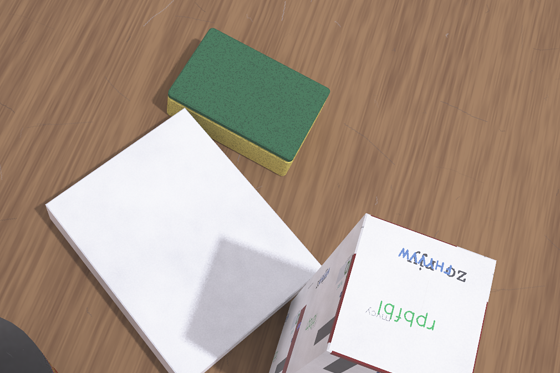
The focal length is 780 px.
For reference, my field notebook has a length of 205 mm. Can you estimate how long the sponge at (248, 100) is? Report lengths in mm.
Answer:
103 mm
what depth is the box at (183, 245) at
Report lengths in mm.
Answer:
524 mm
